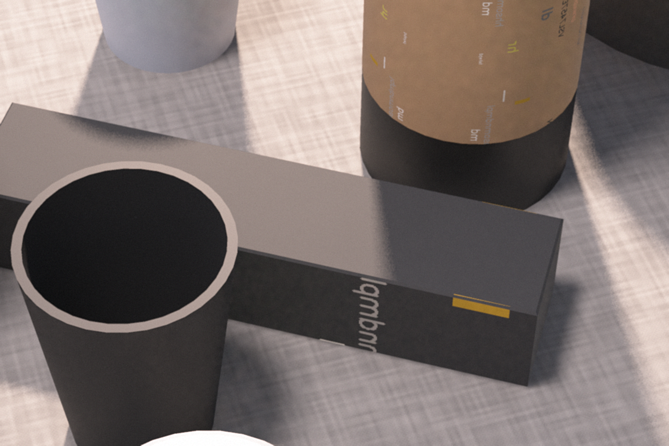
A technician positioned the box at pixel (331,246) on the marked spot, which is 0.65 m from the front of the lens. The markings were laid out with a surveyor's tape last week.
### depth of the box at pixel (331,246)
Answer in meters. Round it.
0.65 m

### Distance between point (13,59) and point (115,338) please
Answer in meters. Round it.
0.22 m

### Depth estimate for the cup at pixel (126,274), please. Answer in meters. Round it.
0.64 m

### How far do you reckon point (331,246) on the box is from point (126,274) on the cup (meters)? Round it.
0.07 m

